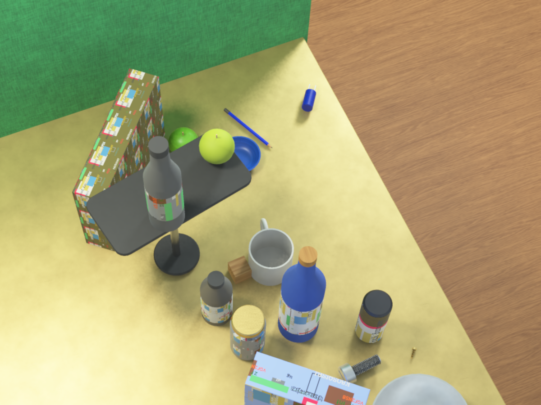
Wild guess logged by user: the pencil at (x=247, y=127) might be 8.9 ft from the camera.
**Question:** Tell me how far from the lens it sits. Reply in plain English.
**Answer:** The camera is 7.1 ft from the pencil at (x=247, y=127).

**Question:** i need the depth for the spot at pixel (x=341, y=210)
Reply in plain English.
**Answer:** About 6.8 ft.

